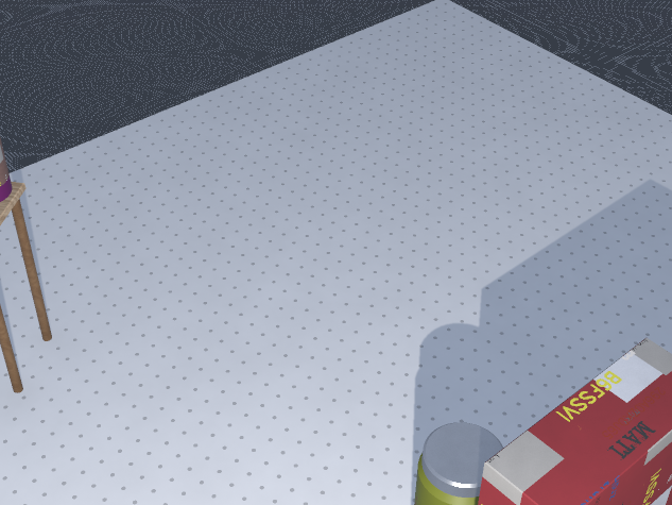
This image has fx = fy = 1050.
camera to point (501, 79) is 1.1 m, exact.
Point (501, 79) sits 1.1 m from the camera.
